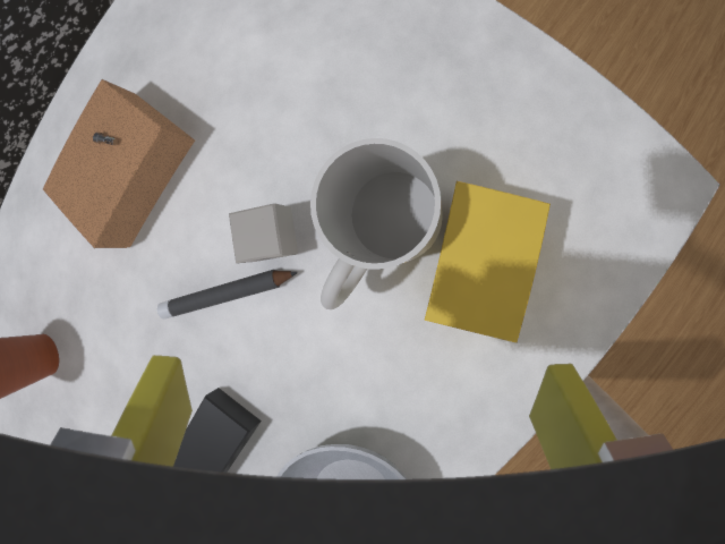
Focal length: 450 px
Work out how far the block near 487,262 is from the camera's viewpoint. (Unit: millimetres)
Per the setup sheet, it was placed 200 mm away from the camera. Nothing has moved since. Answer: 200 mm
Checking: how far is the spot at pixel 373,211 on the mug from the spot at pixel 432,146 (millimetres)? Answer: 50 mm
